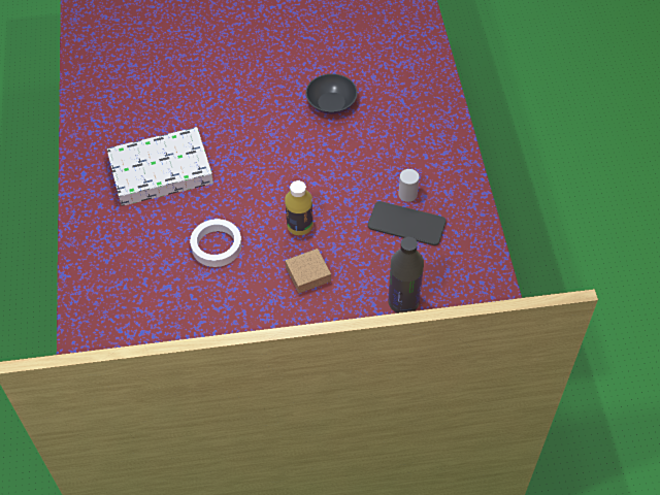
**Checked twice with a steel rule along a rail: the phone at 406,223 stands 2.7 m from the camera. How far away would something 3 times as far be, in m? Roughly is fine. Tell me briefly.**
That comes to 8.1 m.

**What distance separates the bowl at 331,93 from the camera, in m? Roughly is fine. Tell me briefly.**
The depth is 3 m.

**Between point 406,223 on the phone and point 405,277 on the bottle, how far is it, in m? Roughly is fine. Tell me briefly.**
Straight line: 0.3 m.

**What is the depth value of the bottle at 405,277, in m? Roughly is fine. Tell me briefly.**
Depth: 2.4 m.

